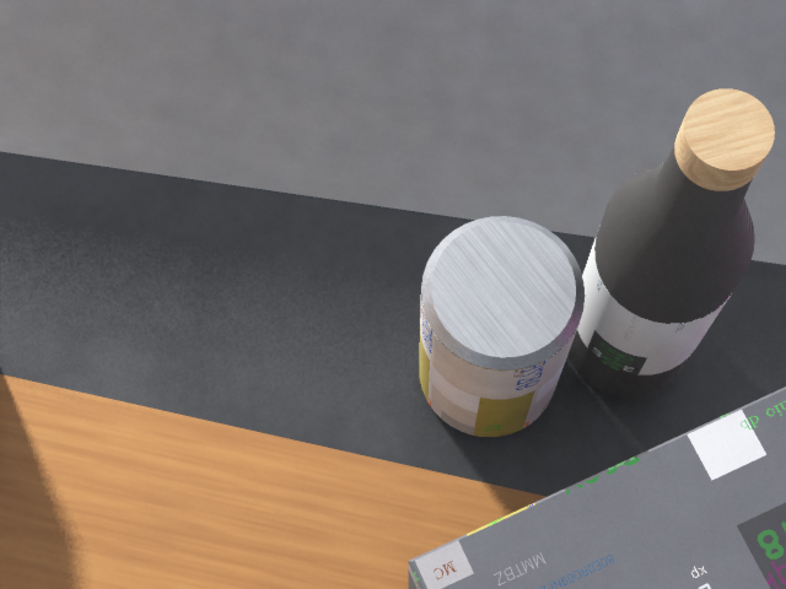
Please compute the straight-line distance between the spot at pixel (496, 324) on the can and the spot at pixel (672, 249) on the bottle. 78 millimeters
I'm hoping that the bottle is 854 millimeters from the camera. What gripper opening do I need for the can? 63 millimeters
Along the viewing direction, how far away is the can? 558 millimeters
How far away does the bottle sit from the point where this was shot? 520 millimeters
